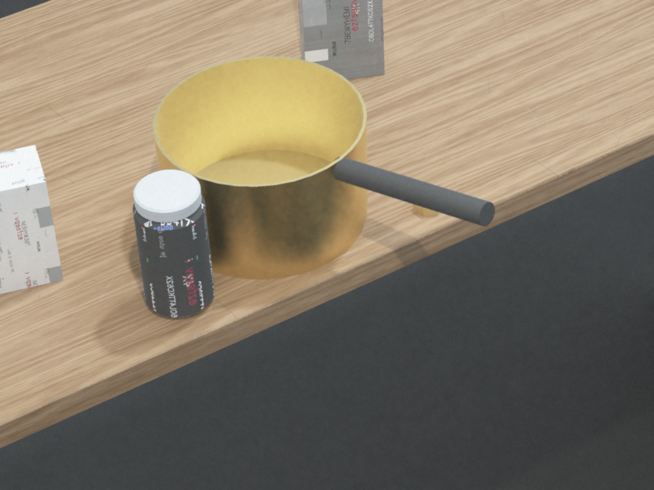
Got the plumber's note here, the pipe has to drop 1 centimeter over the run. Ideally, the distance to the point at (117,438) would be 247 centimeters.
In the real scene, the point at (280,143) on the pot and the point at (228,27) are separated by 23 centimeters, point to point.
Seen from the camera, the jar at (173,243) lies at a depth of 175 centimeters.
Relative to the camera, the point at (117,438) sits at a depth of 301 centimeters.
